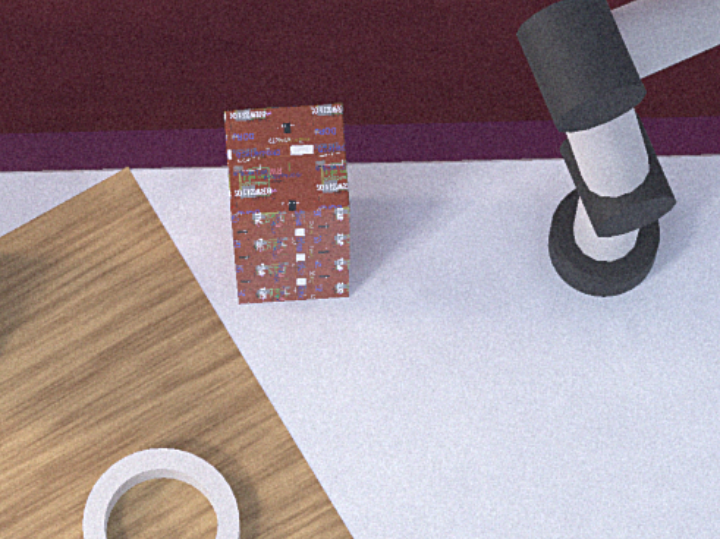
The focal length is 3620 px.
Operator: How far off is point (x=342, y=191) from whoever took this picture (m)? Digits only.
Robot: 2.31
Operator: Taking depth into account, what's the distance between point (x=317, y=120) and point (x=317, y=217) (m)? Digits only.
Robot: 0.06
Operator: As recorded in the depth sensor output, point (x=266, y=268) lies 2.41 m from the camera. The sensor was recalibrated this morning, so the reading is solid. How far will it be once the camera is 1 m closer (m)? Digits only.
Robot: 1.41
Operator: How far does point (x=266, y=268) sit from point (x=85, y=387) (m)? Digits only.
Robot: 0.16
